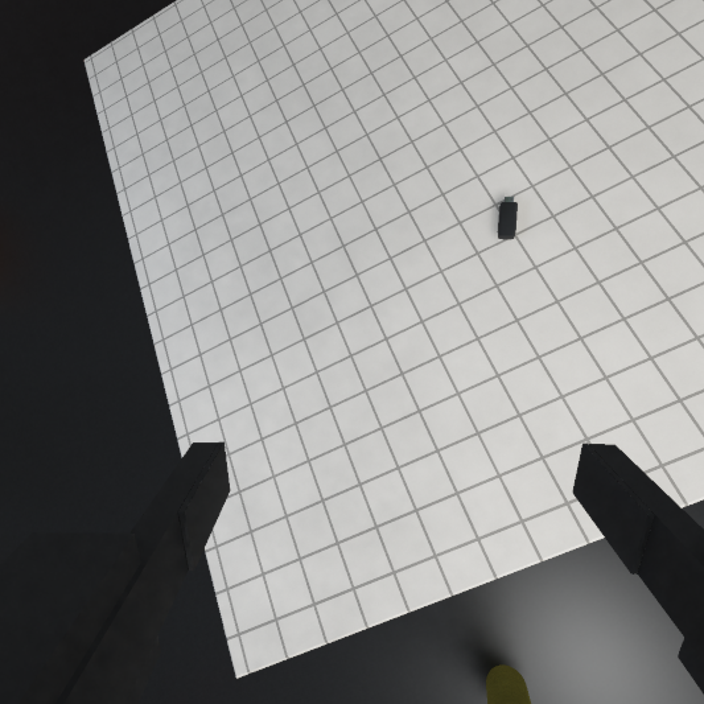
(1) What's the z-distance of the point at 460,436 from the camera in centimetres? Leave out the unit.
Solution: 33.5
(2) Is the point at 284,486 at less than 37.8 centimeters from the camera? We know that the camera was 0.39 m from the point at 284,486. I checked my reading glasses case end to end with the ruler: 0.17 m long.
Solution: No
